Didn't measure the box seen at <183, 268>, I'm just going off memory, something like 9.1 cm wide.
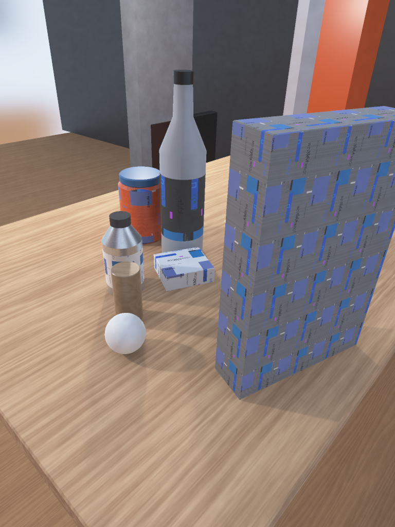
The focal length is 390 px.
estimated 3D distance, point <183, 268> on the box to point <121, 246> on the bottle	11.4 cm.
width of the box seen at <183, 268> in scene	8.7 cm.
